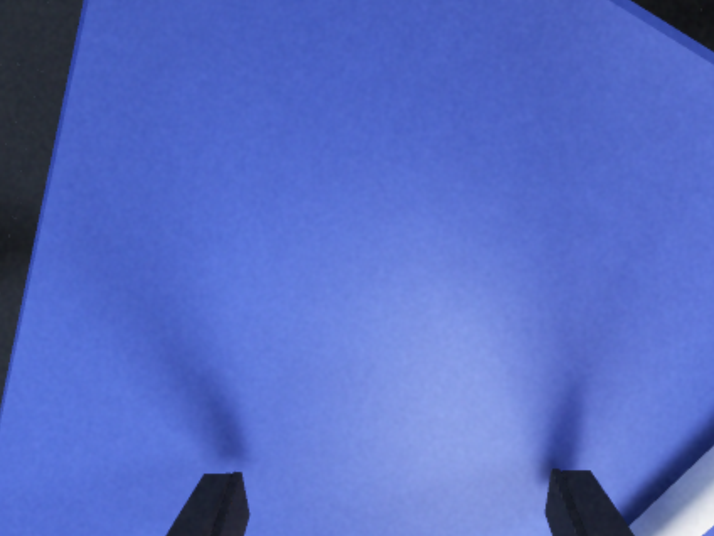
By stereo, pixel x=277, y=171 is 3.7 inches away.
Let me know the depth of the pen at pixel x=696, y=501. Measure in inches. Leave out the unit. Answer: 4.4
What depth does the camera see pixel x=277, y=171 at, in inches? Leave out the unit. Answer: 3.7
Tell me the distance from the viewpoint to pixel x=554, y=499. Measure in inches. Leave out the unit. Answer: 4.5
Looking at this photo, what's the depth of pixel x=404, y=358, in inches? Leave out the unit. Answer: 4.4
